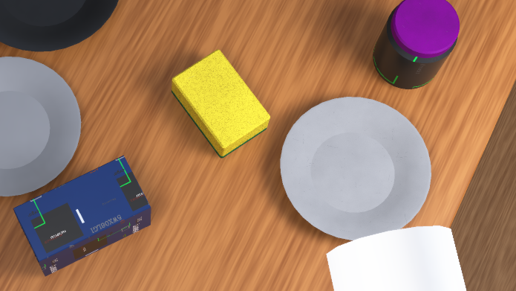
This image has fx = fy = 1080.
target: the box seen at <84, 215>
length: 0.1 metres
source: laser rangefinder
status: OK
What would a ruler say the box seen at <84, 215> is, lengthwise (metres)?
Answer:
0.1 metres
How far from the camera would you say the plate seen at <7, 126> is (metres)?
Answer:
0.95 metres
